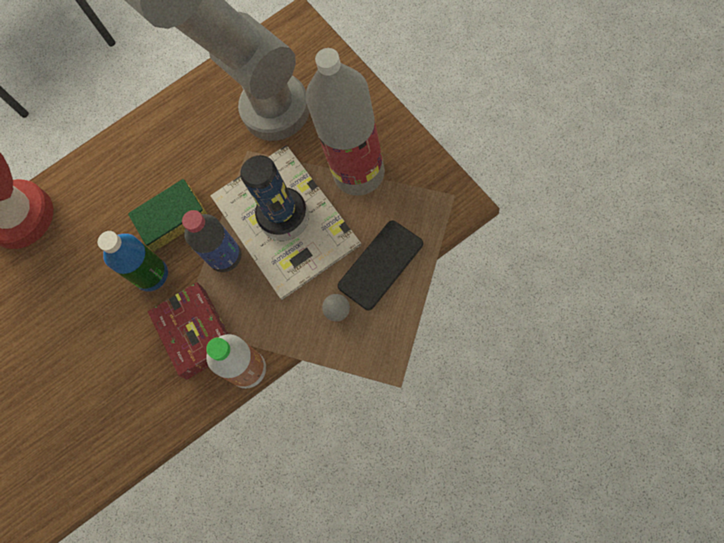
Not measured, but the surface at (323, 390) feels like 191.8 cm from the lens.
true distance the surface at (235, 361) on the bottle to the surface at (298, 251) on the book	23.5 cm
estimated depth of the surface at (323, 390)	185.7 cm
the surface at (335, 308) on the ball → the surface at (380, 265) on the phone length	10.8 cm
